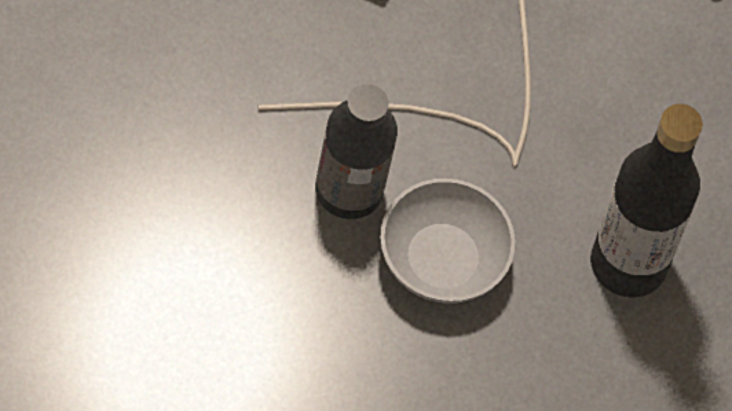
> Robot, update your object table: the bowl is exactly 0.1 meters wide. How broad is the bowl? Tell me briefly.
0.1 meters
